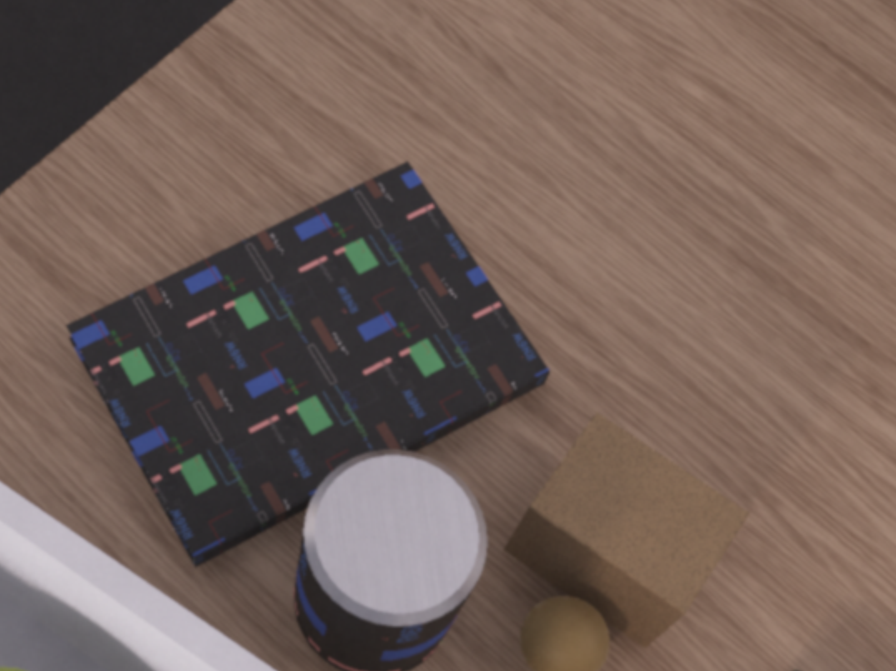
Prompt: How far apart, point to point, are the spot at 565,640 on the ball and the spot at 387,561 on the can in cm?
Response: 11.2

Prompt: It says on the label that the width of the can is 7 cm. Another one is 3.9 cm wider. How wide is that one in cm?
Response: 10.9

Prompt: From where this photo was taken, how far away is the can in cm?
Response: 59.7

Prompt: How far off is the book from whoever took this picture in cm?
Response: 73.2

